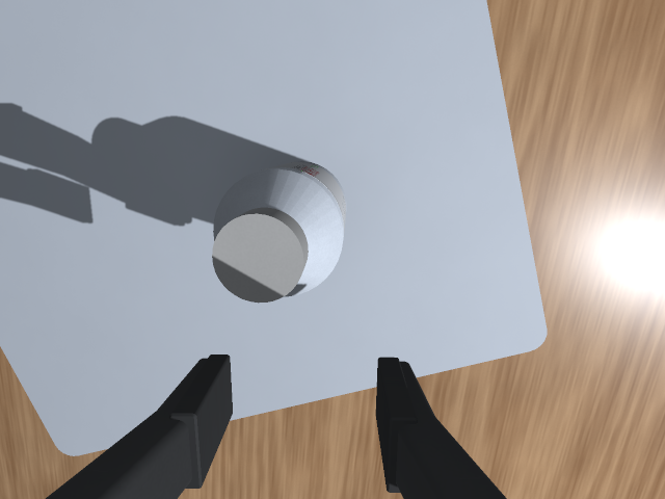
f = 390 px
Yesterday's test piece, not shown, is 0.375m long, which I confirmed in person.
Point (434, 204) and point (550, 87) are 0.086m apart.
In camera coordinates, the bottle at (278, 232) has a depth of 0.124m.
